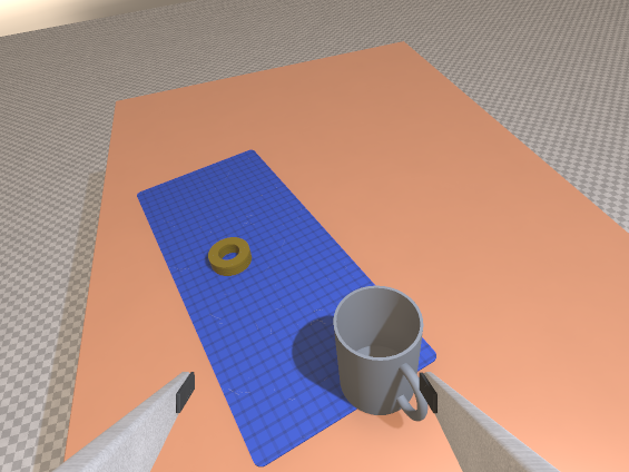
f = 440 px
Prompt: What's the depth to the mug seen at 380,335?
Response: That's 51.8 cm.

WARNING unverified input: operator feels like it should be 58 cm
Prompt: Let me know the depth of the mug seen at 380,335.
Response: Estimated at 51.8 cm.

